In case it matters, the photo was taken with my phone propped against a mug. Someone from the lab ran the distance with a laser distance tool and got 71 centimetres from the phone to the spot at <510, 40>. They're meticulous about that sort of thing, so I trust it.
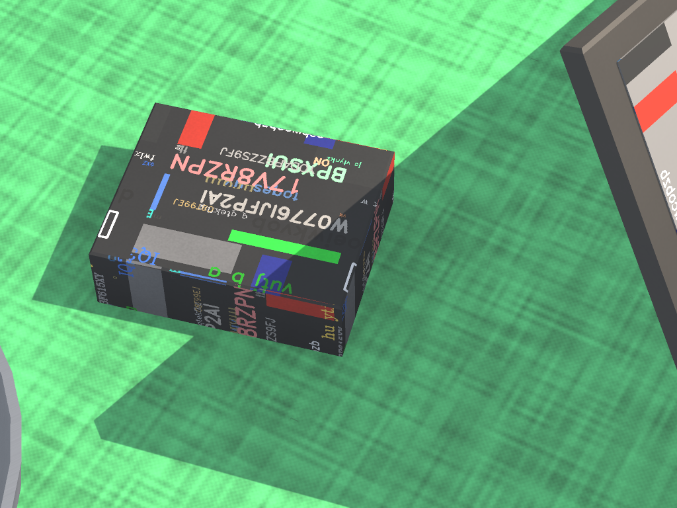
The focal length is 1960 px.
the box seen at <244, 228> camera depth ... 62.5 centimetres
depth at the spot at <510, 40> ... 71 centimetres
